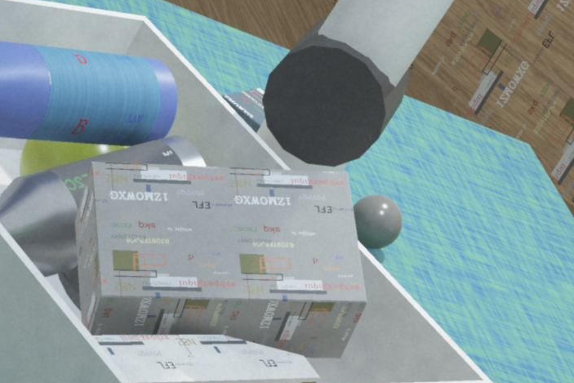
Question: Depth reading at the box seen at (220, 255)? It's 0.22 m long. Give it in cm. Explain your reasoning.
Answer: True span ≈ 22.0 cm (as stated)
Endpoints: (77, 254), (361, 266)
Span in pixels = sqrt((361 - 77)^2 + (266 - 254)^2) = 284 px
Focal length ≈ 2160 px
Depth = focal length * true span / span in pixels = 2160 * 22.0 / 284 = 167.3 cm
